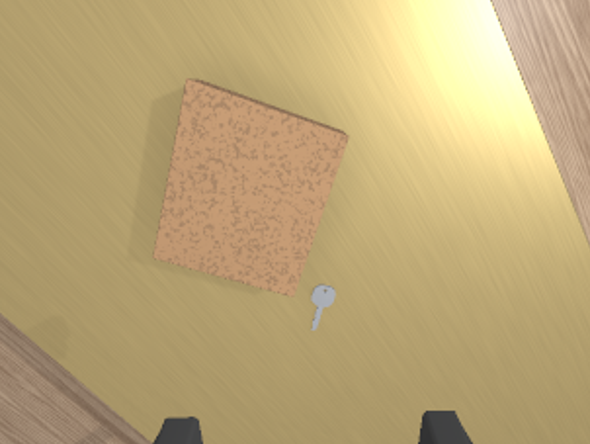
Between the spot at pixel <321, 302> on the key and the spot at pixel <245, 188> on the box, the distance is 0.164 m.
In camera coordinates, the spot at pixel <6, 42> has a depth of 0.394 m.
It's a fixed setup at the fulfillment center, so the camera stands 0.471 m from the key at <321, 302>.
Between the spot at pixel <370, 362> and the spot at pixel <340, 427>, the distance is 0.112 m.
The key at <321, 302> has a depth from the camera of 0.471 m.
